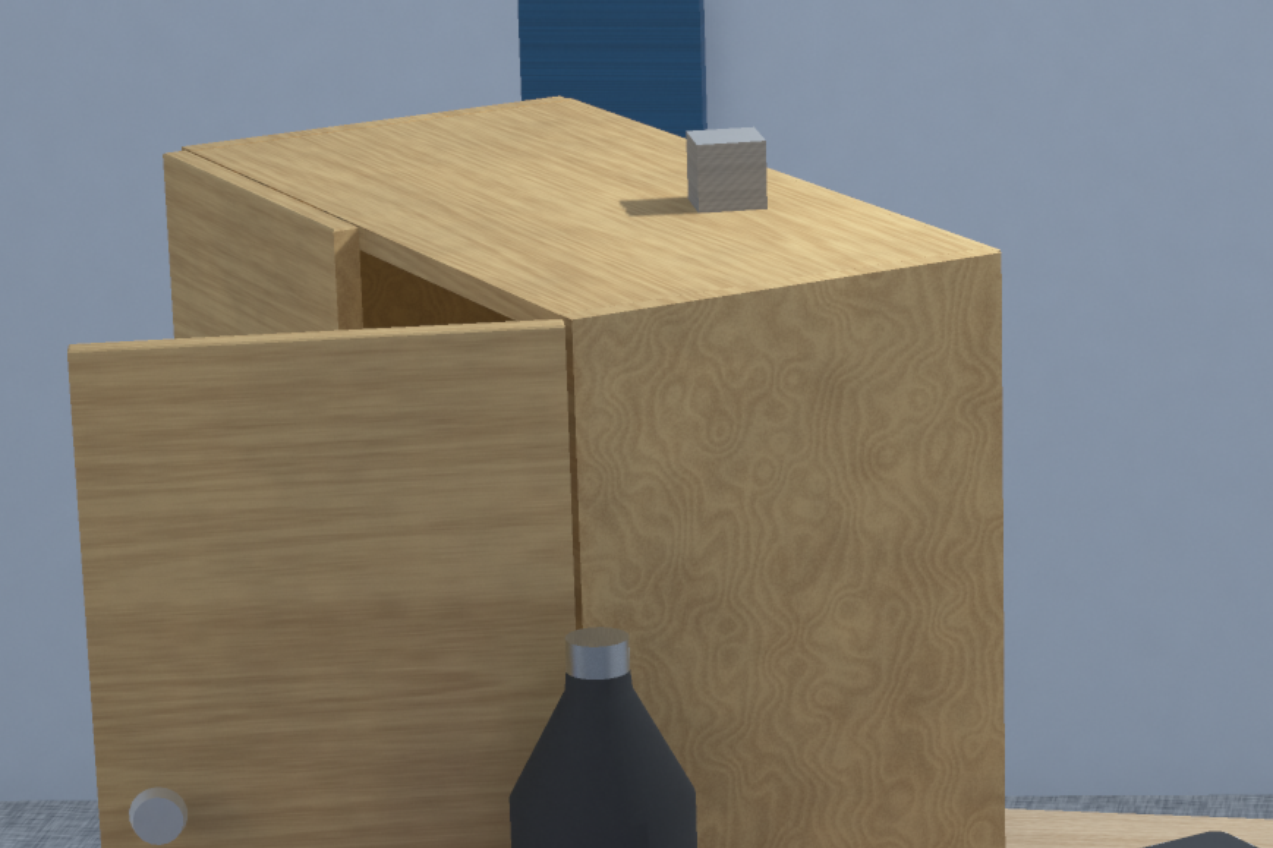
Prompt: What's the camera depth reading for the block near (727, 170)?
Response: ~2.36 meters

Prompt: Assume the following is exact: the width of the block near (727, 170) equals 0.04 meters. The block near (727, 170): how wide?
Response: 0.04 meters

